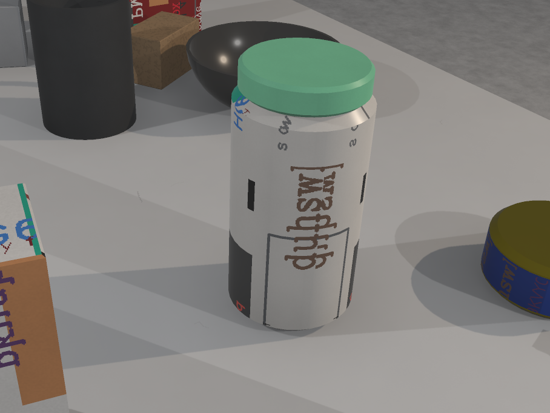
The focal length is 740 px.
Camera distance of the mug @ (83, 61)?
Roughly 55.5 cm.

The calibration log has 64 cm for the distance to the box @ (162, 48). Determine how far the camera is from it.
64 cm.

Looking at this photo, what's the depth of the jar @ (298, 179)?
Roughly 34.5 cm.

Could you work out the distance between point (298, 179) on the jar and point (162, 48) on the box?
Roughly 33.8 cm.

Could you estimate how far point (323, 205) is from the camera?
Roughly 35.5 cm.

